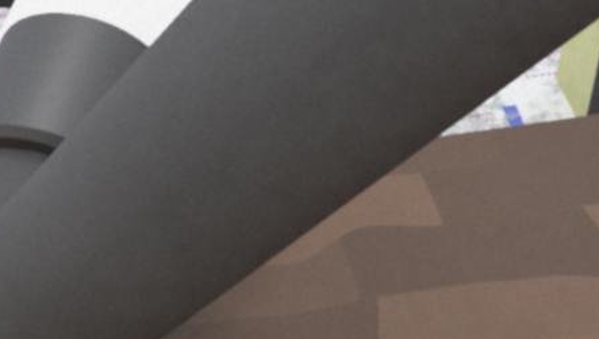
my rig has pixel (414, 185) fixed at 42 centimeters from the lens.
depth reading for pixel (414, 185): 42 centimeters
